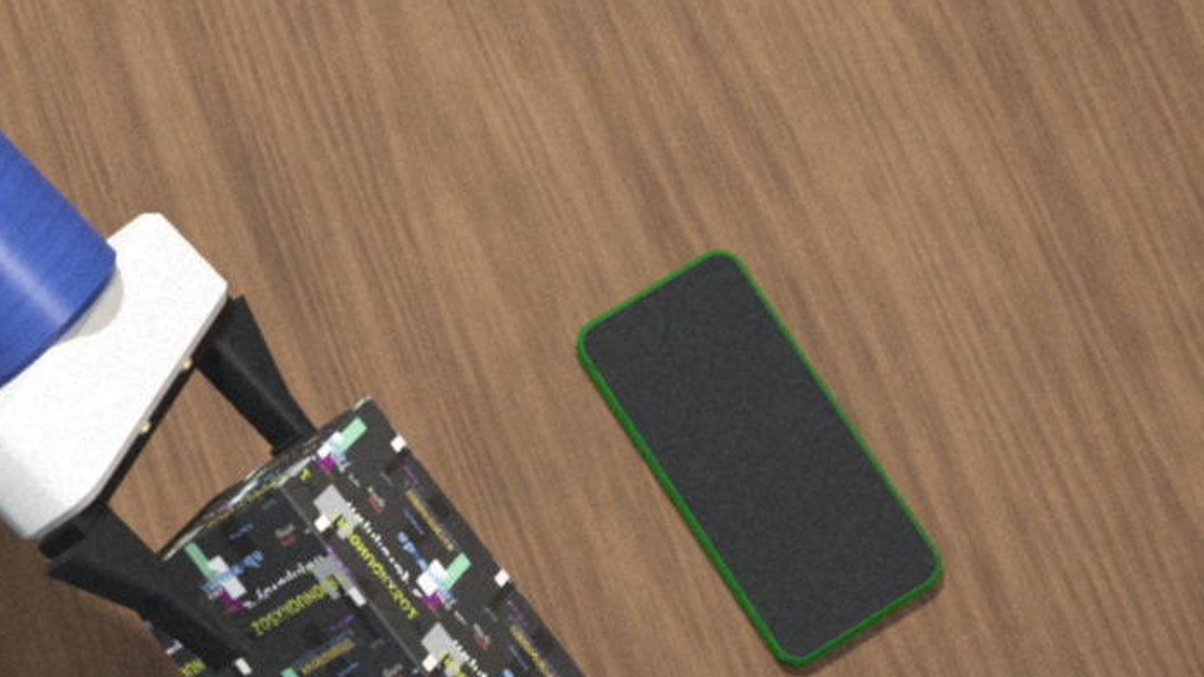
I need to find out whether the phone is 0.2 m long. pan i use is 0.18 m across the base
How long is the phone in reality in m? 0.14 m
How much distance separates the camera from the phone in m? 1.27 m
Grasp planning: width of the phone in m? 0.07 m
